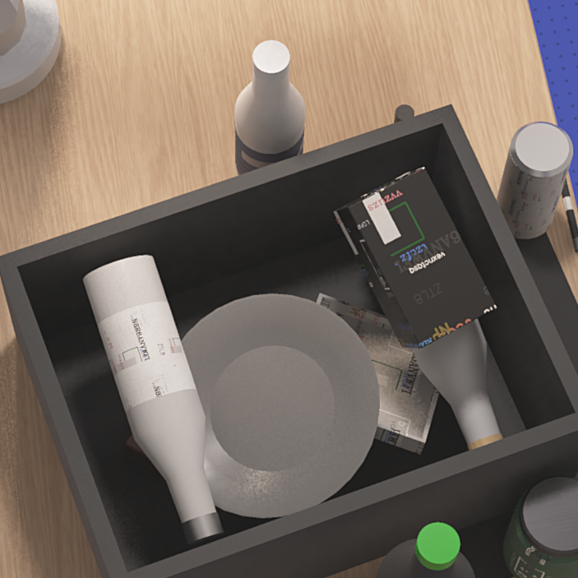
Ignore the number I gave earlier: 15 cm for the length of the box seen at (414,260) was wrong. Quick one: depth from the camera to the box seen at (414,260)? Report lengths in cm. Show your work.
Real size ~ 12.7 cm
Edge pixels: (377, 188), (451, 331)
Size in pixels = sqrt((451 - 377)**2 + (331 - 188)**2) = 161 px
Focal length ~ 2180 px
Distance from the camera = focal length * real size / size in pixels = 2180 * 12.7 / 161 = 172.0 cm
